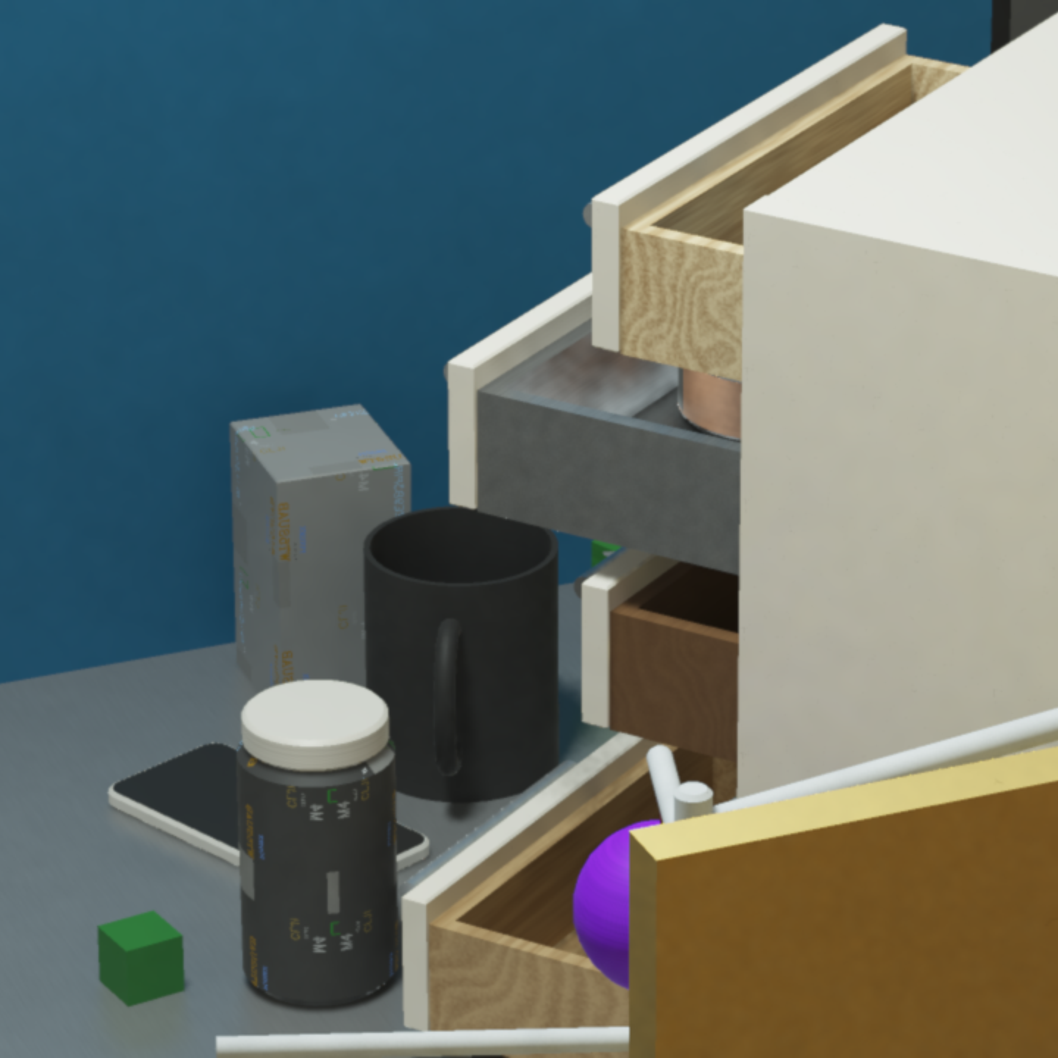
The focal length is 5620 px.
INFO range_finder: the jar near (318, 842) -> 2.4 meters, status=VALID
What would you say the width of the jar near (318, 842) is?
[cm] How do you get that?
Depth = 240.0 cm, as given
Endpoints: (240, 845), (396, 841)
Apparent span = sqrt((396 - 240)^2 + (845 - 841)^2) = 156 px
Physical span = depth * apparent span / focal length = 240.0 * 156 / 5620 = 6.7 cm
